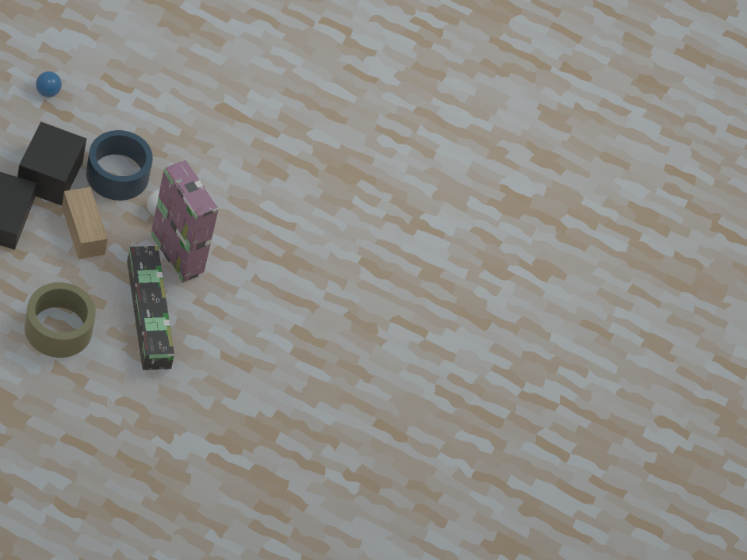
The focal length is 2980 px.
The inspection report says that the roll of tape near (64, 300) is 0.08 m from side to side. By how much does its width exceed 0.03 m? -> That would be 0.05 m.
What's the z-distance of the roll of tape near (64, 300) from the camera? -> It's 3.59 m away.
